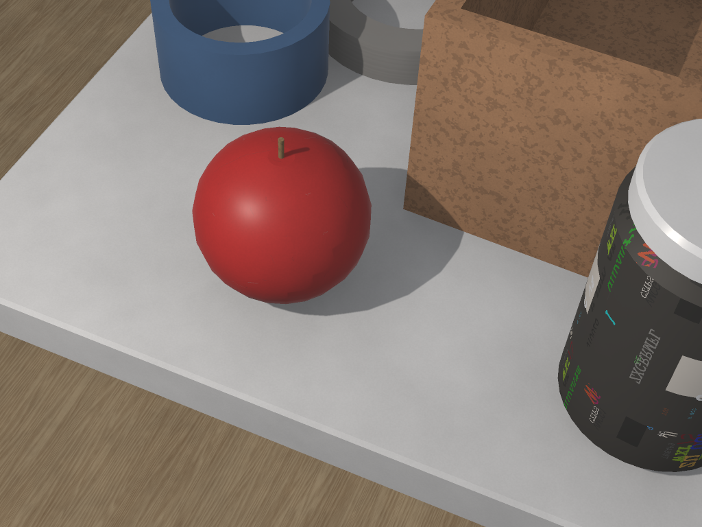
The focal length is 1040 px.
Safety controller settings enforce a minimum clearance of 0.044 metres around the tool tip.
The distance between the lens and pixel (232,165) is 0.447 metres.
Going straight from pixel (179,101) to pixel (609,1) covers 0.273 metres.
